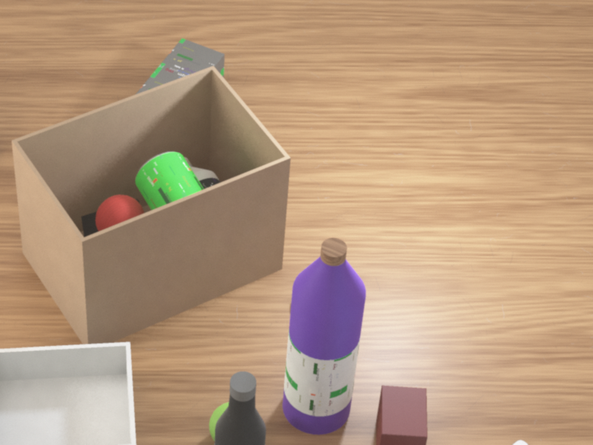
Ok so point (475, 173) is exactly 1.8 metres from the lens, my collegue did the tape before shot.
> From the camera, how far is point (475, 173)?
1.8 metres.
